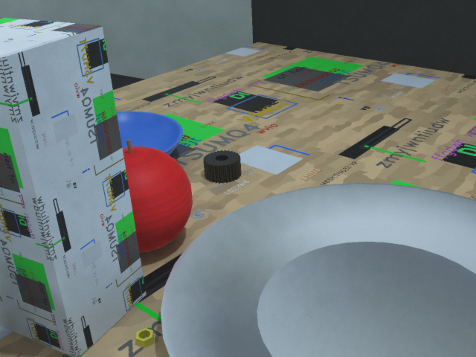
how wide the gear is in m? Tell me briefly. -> 0.033 m wide.
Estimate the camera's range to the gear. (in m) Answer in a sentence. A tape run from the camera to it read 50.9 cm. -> It's 0.509 m, as stated.
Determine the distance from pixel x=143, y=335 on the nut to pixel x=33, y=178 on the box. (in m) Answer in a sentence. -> It comes to 0.124 m.
